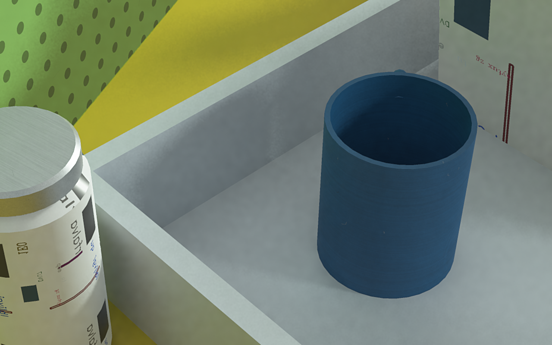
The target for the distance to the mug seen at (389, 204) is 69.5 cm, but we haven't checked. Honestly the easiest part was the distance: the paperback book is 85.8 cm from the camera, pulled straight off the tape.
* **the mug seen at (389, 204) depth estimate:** 56.8 cm
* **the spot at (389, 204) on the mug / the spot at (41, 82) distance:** 44.9 cm
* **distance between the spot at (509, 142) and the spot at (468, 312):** 14.9 cm
